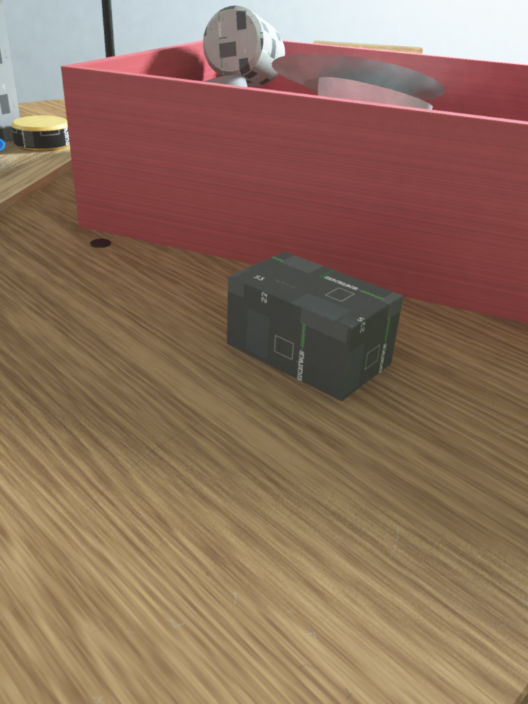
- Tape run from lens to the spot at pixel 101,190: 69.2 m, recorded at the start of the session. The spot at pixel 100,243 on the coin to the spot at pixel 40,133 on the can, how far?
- around 34.4 centimetres
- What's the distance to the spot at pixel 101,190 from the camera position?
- Roughly 69.2 centimetres. The 69.2 m figure must have the wrong number or unit.
